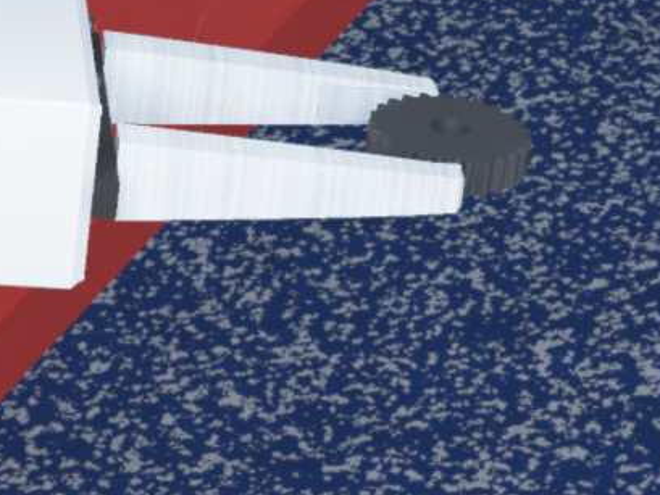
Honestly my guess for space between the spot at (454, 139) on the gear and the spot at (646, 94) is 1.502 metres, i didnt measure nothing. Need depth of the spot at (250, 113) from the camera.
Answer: About 1.126 metres.
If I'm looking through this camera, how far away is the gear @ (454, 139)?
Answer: About 1.103 metres.
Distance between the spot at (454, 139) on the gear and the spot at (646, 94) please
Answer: About 1.846 metres.
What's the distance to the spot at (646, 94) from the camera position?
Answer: About 2.939 metres.
